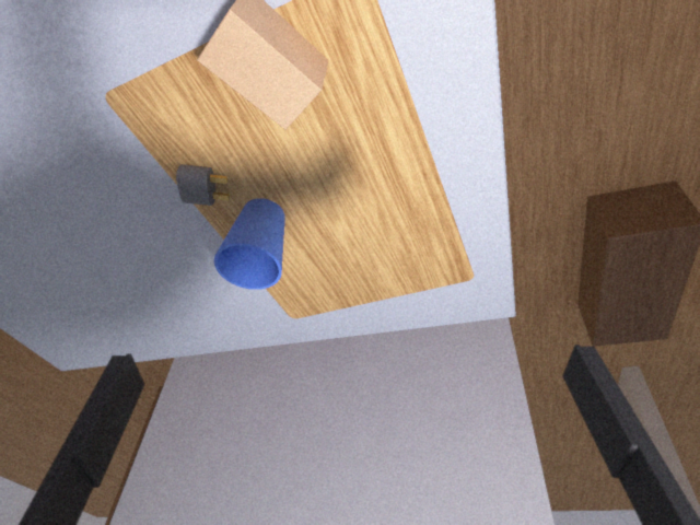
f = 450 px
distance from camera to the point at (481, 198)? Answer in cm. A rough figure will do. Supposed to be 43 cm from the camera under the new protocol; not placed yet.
46

